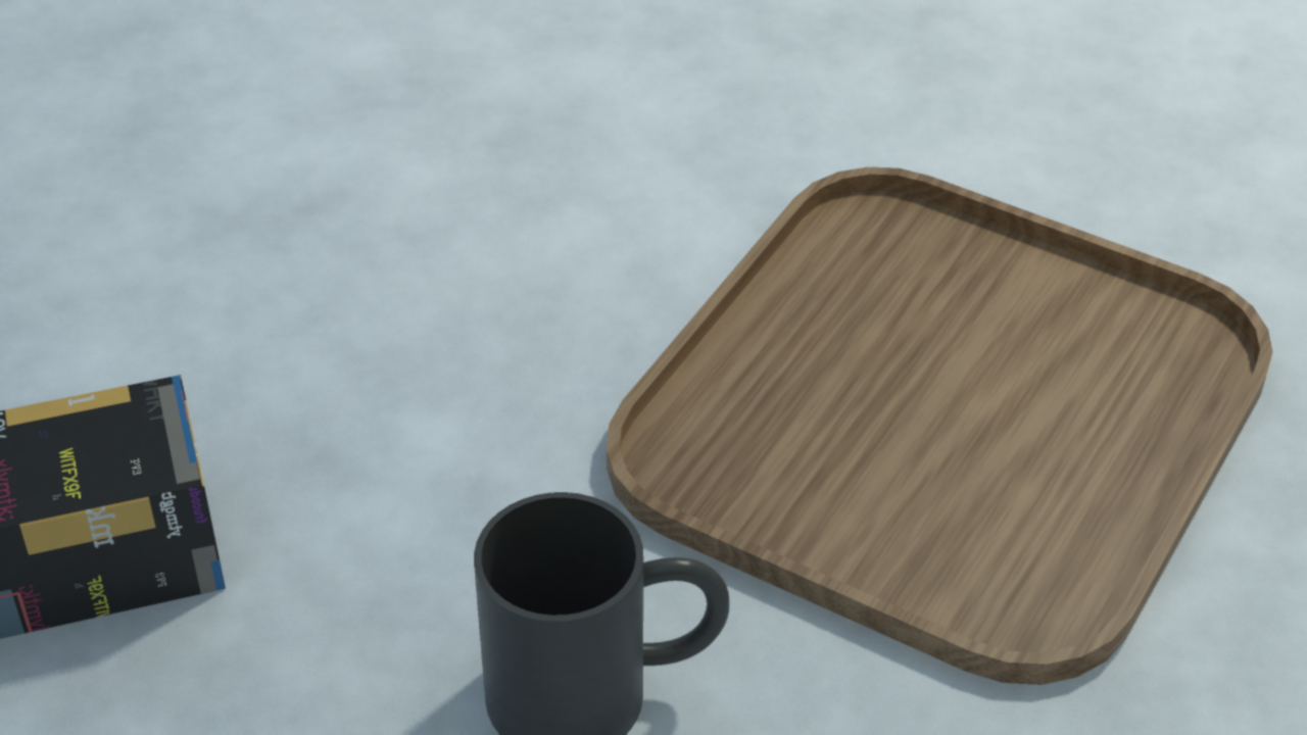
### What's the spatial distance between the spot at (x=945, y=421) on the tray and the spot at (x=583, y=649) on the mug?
~26.8 centimeters.

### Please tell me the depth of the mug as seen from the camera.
~86.4 centimeters.

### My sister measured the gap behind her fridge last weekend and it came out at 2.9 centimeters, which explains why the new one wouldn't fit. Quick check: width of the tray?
~26.3 centimeters.

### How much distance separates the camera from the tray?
~105.3 centimeters.

